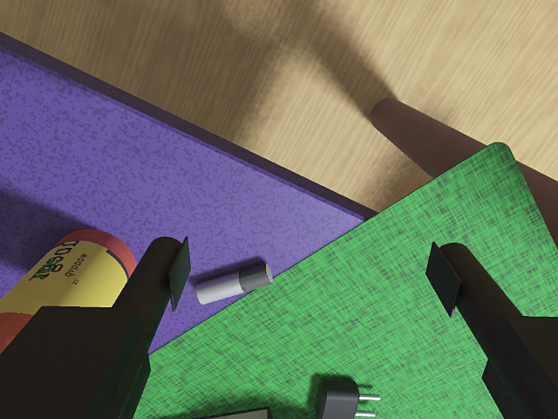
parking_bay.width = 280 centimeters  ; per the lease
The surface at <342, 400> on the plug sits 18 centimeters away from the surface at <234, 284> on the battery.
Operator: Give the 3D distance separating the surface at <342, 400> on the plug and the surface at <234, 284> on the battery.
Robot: 18 centimeters
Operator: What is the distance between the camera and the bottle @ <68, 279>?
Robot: 27.6 centimeters
